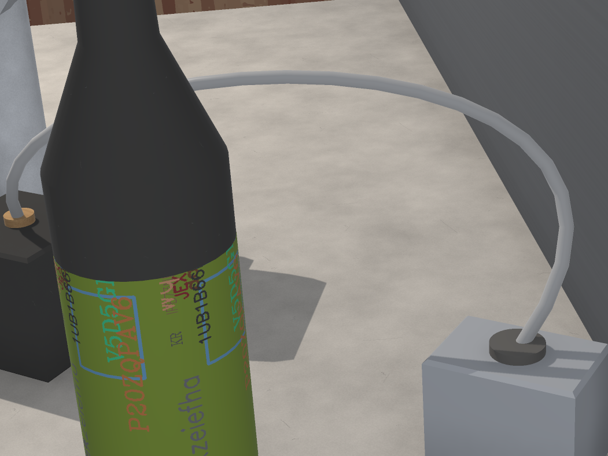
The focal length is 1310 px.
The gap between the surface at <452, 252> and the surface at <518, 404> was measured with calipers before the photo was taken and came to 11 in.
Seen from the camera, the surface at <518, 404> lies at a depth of 23.9 in.
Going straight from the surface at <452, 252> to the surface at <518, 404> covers 11 in.
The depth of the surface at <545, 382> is 23.6 in.
